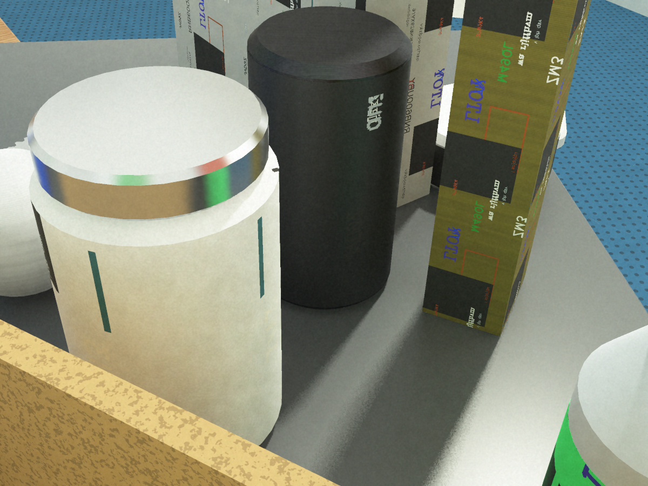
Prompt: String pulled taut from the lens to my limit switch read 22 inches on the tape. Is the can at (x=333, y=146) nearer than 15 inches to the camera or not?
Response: Yes.

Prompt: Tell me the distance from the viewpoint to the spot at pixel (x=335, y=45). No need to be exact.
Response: Approximately 12 inches.

